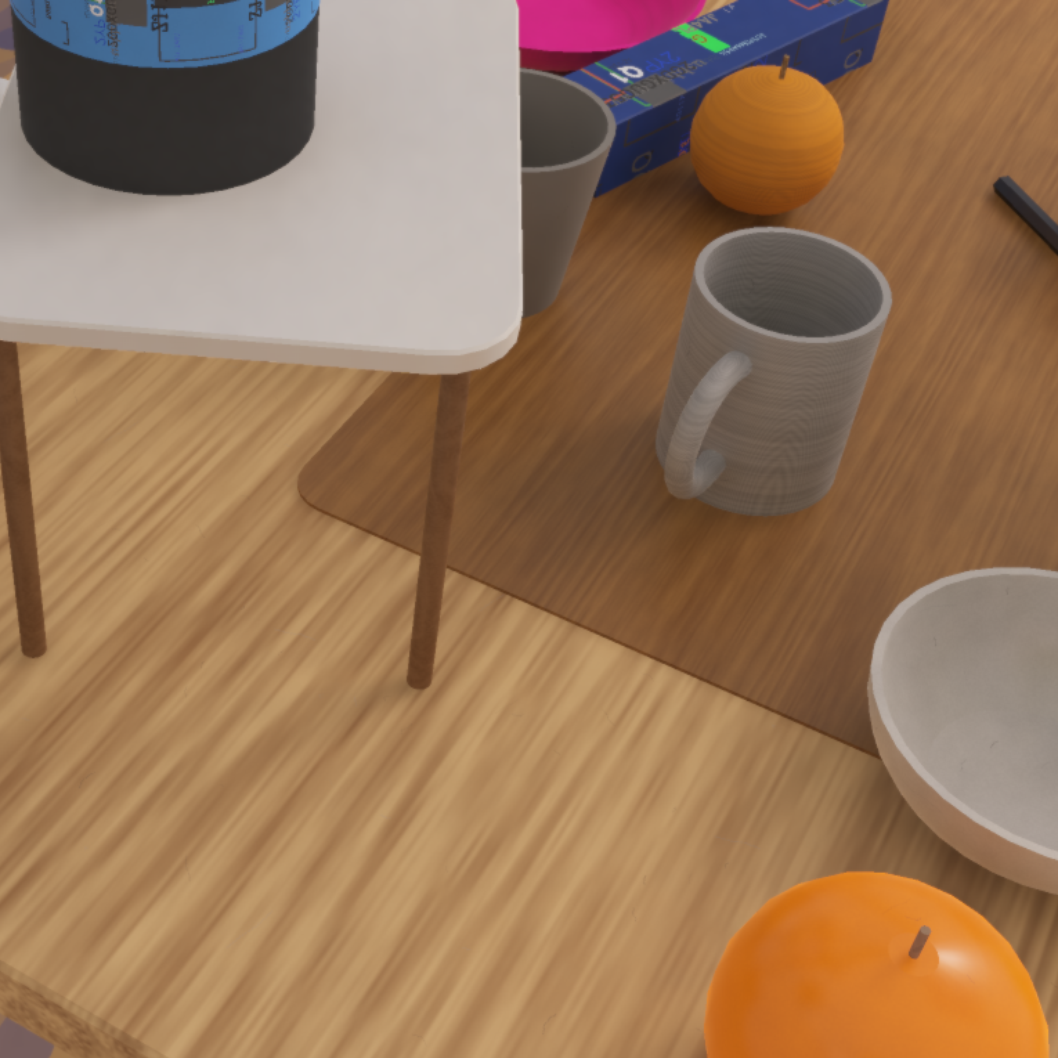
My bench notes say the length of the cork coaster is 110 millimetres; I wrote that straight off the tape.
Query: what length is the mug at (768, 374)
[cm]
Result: 10.3
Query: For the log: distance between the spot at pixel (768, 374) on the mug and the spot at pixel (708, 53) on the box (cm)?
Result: 27
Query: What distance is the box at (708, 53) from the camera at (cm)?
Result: 80.5
